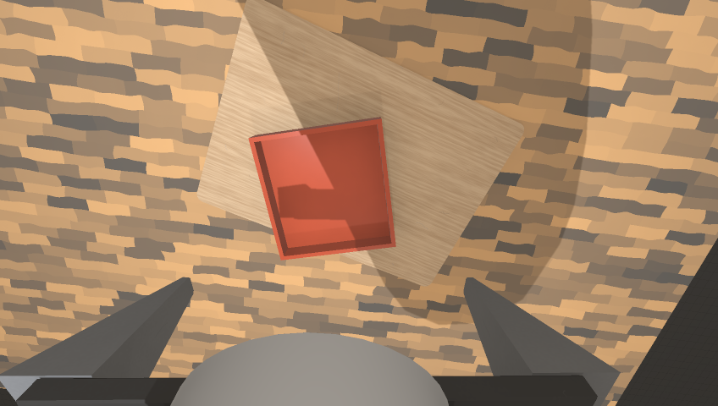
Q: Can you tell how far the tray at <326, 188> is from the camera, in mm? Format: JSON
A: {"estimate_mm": 319}
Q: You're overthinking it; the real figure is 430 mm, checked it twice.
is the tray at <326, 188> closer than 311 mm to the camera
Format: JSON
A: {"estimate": false}
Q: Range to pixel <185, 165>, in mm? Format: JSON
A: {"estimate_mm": 428}
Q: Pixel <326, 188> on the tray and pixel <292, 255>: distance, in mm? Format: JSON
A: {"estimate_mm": 109}
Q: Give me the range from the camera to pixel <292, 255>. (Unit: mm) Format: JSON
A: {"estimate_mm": 442}
